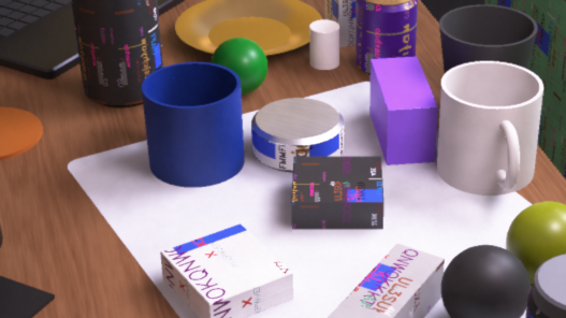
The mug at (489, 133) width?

8.5 centimeters

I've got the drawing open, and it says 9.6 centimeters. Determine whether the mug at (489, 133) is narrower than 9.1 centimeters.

no

